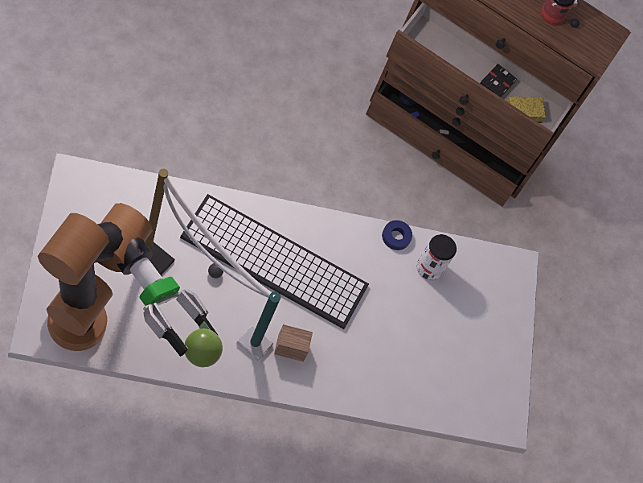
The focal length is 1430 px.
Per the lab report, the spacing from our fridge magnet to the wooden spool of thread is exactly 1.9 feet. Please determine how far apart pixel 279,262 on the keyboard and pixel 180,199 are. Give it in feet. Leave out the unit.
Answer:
1.4
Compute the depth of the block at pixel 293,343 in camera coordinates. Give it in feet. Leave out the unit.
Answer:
10.5
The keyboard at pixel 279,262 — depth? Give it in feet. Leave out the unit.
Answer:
10.9
